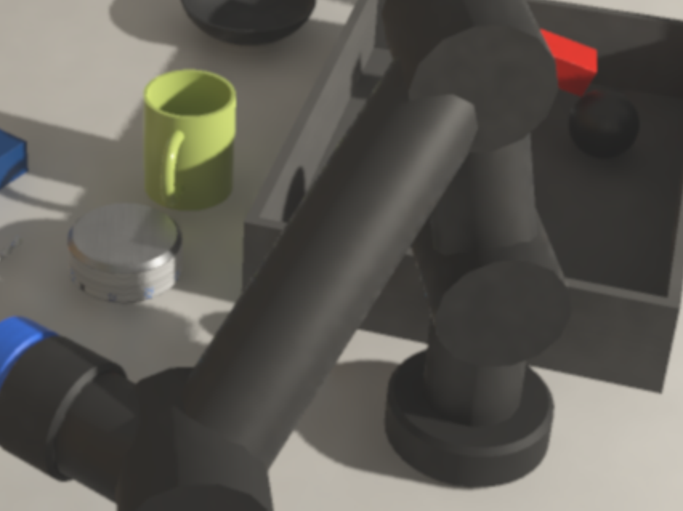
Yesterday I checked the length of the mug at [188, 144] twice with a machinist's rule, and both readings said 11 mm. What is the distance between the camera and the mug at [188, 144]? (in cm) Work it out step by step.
11 mm can't be right, so I'll go by the picture.
Physical size: about 11.1 cm
Opposite edges: (189, 71), (189, 210)
Size in the image = 210 - 71 = 139 px
Focal length: about 1680 px
Depth = focal length * physical size / size in the image = 1680 * 11.1 / 139 = 134.2 cm
